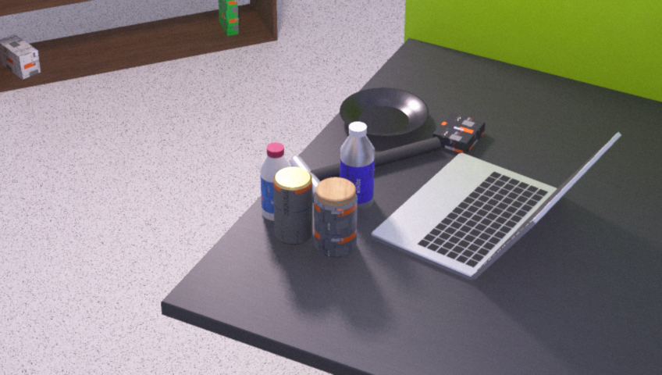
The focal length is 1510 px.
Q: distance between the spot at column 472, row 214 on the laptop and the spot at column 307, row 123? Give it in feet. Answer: The distance from the spot at column 472, row 214 on the laptop to the spot at column 307, row 123 is 5.8 feet.
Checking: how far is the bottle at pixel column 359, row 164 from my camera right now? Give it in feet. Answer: The bottle at pixel column 359, row 164 is at a depth of 8.6 feet.
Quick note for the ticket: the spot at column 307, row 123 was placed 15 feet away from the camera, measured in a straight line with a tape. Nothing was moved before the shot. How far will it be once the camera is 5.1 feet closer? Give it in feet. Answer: Going by the figure you gave, it's 9.9 feet.
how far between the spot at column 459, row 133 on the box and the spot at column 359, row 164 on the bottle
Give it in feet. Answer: The straight-line distance between the spot at column 459, row 133 on the box and the spot at column 359, row 164 on the bottle is 1 foot.
